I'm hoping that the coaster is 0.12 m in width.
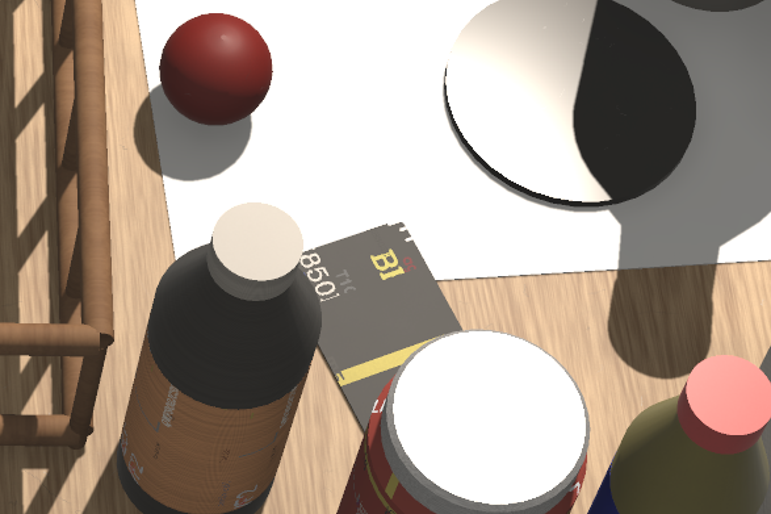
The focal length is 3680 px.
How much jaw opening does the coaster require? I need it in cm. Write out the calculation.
Distance from the camera ≈ 145.0 cm
Endpoints: (456, 41), (683, 154)
Span in pixels = √((683 - 456)² + (154 - 41)²) = 254 px
True span = distance from the camera × span in pixels / focal length = 145.0 × 254 / 3680 = 10.0 cm
